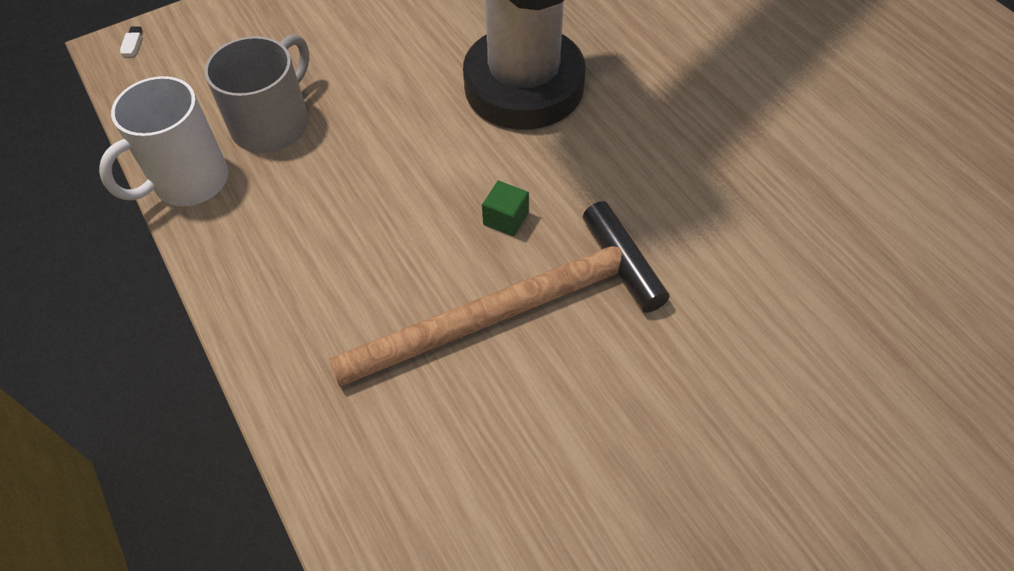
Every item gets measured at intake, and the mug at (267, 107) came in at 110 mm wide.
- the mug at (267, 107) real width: 110 mm
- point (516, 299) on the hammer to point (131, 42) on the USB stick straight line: 751 mm
